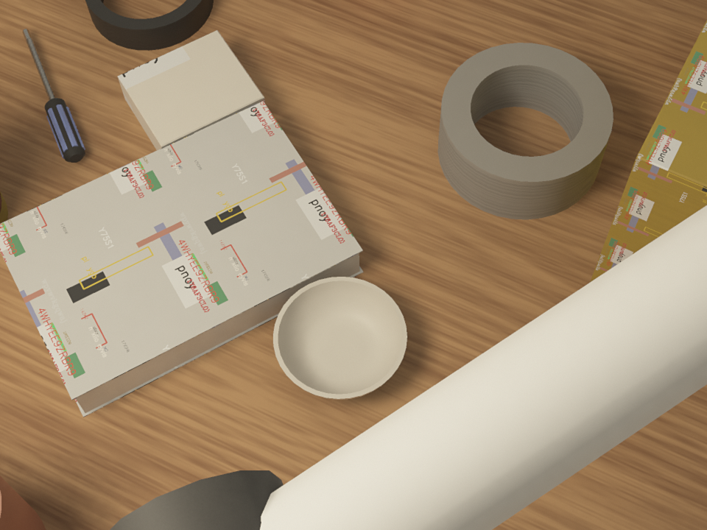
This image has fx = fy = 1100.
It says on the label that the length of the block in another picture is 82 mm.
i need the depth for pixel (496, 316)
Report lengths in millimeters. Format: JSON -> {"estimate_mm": 720}
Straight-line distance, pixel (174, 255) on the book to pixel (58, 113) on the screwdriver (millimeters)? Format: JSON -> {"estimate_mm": 157}
